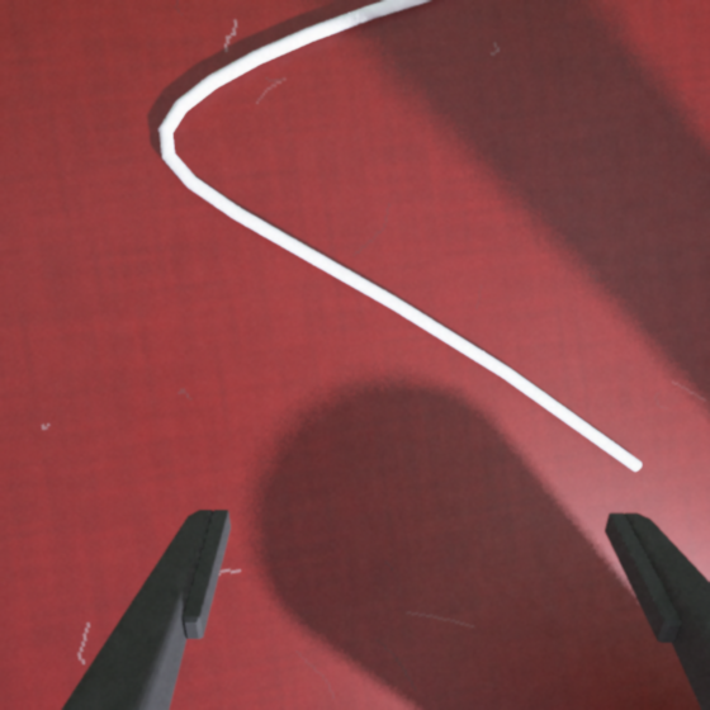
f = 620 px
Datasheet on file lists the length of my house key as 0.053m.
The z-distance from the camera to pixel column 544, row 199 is 0.19m.
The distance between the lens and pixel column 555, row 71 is 0.19m.
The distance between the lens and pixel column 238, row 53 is 0.178m.
